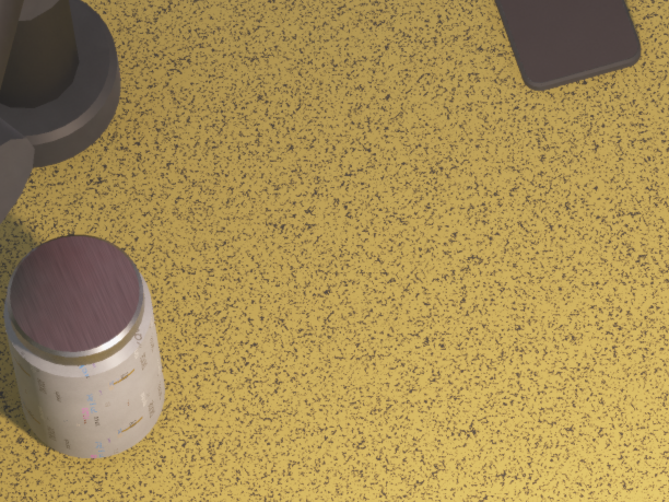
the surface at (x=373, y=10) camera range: 3.16 metres
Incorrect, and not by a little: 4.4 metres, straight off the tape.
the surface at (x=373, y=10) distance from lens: 4.4 metres
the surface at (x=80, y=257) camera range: 4.11 metres
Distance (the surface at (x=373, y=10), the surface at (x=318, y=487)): 0.42 metres
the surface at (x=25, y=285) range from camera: 4.1 metres
